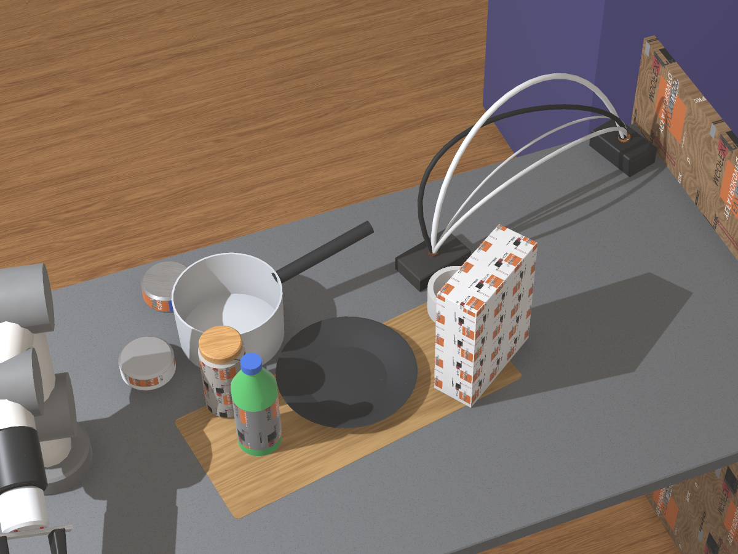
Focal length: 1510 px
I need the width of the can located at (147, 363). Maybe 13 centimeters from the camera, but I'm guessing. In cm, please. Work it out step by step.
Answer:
Distance from the camera ~ 230.2 cm
Opposite edges: (120, 368), (174, 357)
Apparent span = sqrt((174 - 120)**2 + (368 - 357)**2) = 55 px
Actual span = distance from the camera * apparent span / focal length = 230.2 * 55 / 1510 = 8.4 cm
